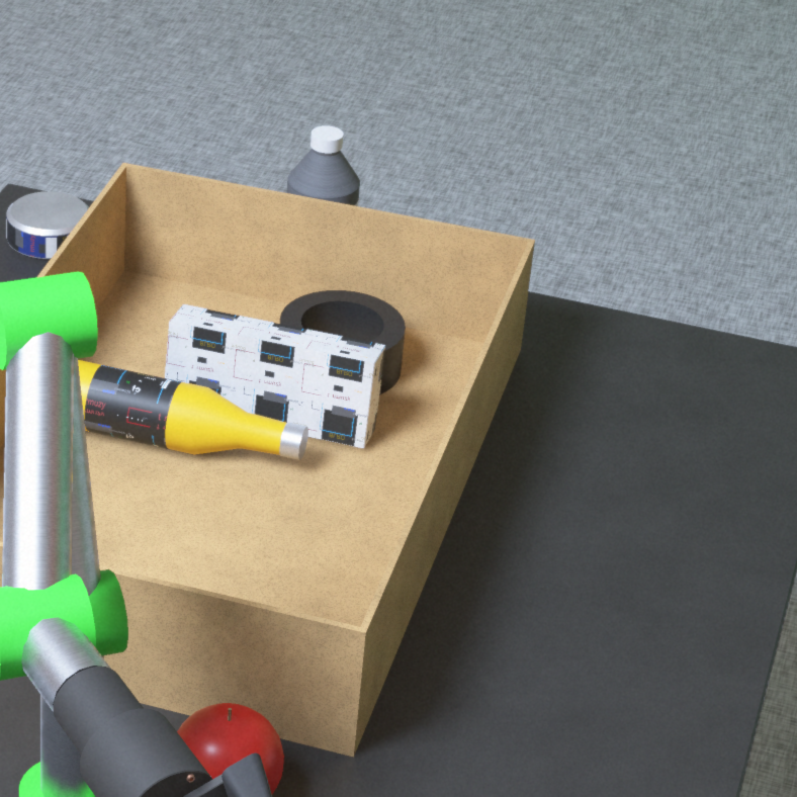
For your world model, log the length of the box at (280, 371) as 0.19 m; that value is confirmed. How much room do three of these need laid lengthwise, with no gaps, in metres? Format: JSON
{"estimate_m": 0.57}
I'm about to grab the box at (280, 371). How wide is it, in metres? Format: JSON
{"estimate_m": 0.08}
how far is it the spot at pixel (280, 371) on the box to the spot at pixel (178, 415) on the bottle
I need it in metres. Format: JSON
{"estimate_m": 0.1}
